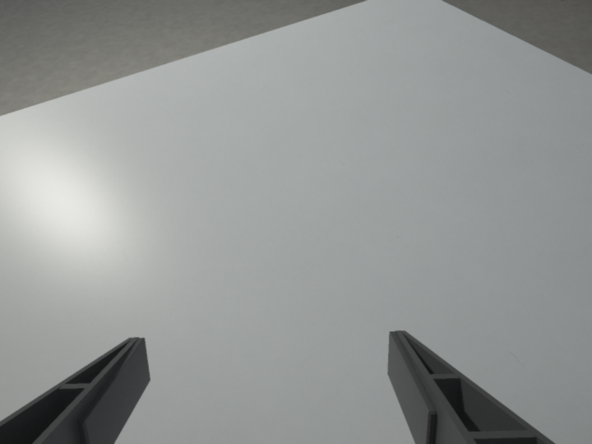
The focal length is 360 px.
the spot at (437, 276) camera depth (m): 0.292
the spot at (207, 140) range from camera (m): 0.419
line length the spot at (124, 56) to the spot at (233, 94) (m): 2.397
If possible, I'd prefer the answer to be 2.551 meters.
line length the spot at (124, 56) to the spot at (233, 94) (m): 2.397
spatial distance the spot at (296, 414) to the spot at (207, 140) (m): 0.303
